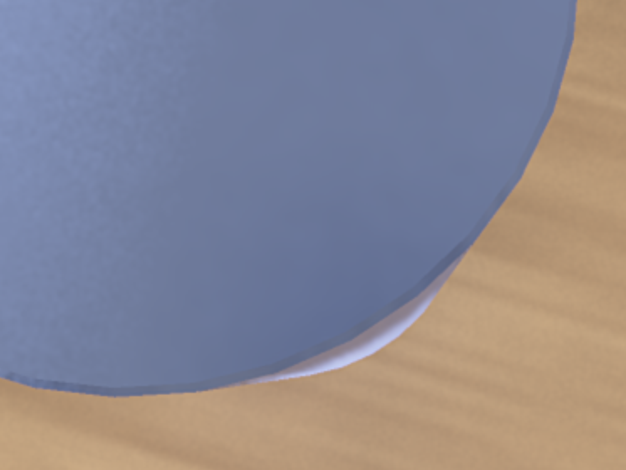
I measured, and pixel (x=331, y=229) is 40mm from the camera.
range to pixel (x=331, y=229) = 40mm
